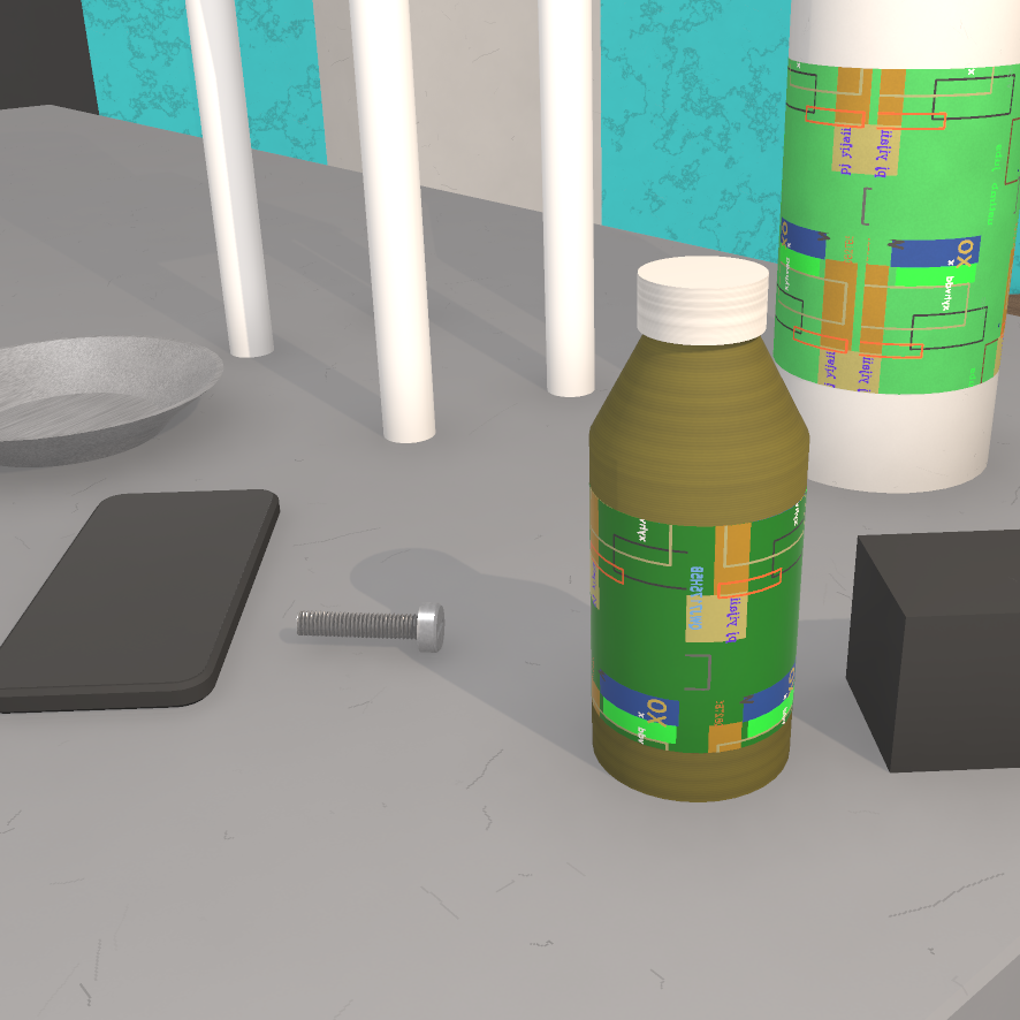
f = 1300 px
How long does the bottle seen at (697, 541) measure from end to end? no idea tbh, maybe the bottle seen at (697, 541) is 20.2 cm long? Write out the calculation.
Distance ≈ 31.6 cm
Edge pixels: (699, 256), (699, 801)
Size in pixels = 801 - 256 = 545 px
Actual size = distance × size in pixels / focal length = 31.6 × 545 / 1300 = 13.2 cm
